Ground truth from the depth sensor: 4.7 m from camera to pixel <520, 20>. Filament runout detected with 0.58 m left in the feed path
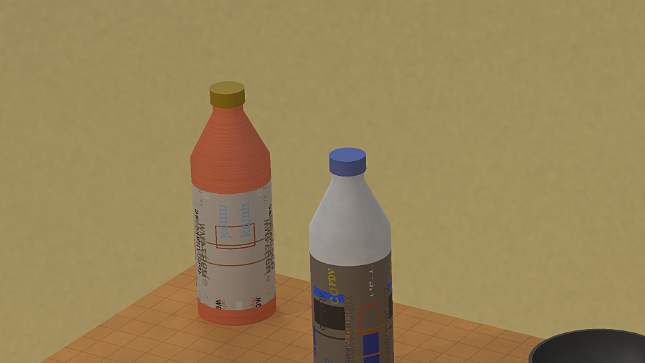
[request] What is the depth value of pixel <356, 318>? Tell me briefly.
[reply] 2.12 m from the camera.
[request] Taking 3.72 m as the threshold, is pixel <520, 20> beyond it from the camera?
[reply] Yep
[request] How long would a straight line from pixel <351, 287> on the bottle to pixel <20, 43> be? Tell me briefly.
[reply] 2.62 m
